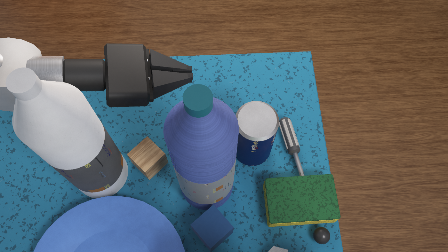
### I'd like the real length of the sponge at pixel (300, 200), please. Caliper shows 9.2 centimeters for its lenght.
9.2 centimeters.

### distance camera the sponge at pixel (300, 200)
52.2 centimeters.

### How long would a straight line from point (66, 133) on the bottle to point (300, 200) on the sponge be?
29.6 centimeters.

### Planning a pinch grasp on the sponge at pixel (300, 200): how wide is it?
6.1 centimeters.

